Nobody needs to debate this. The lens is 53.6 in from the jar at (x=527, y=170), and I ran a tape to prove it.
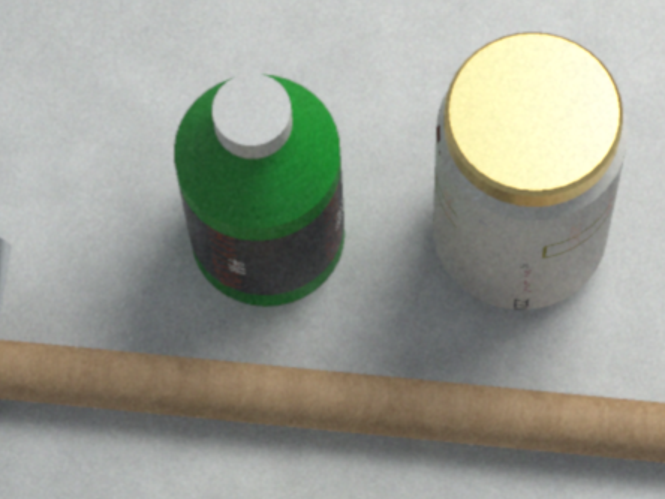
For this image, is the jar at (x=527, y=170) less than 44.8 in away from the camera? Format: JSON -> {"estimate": false}
